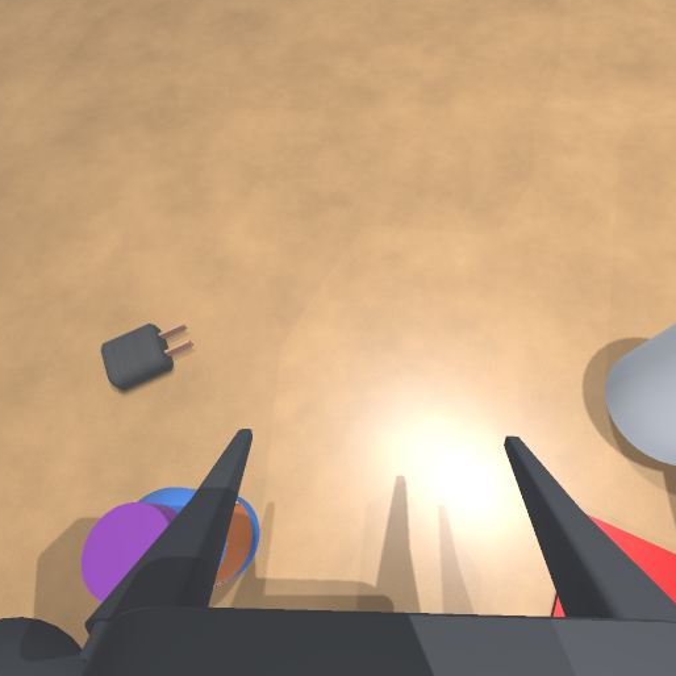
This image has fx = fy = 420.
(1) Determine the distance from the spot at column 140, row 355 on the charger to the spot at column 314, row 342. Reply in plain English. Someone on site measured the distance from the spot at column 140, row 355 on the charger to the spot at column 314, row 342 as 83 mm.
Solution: Measured point to point, the spot at column 140, row 355 on the charger and the spot at column 314, row 342 are 83 mm apart.
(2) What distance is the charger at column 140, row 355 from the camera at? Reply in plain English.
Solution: Seen from the camera, the charger at column 140, row 355 lies at a depth of 201 mm.
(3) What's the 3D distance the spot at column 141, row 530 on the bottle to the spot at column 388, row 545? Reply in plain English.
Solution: The Euclidean distance from the spot at column 141, row 530 on the bottle to the spot at column 388, row 545 measures 102 mm.
